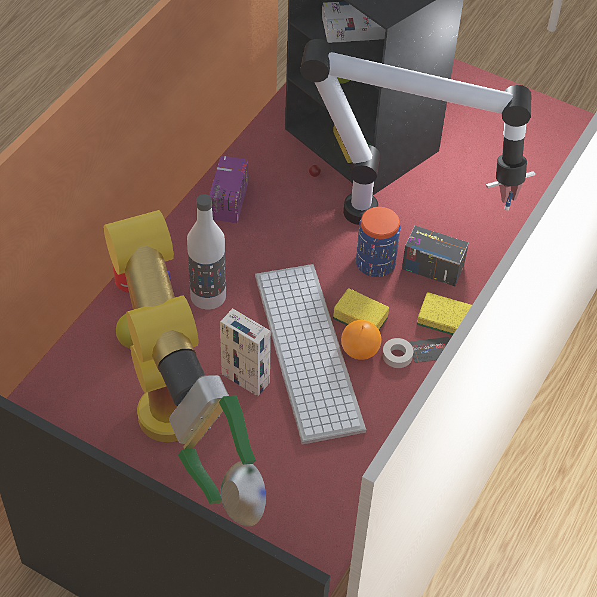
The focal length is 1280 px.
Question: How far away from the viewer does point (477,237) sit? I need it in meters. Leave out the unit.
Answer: 2.86

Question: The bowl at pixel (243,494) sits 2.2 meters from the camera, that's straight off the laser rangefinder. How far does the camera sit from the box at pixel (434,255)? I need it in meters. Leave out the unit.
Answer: 2.99

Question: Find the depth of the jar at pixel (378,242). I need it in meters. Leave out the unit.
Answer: 2.95

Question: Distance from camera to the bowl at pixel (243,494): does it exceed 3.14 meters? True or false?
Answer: false

